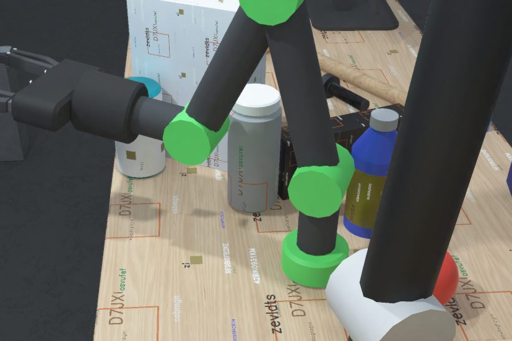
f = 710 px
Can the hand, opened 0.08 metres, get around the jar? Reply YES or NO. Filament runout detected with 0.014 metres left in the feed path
YES
